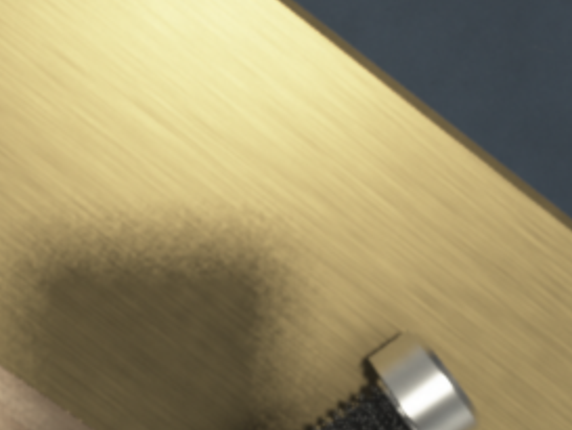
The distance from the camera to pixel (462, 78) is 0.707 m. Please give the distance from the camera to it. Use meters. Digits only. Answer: 0.707
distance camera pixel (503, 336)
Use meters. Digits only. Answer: 0.133
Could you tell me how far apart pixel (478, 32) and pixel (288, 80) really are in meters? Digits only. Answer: 0.61
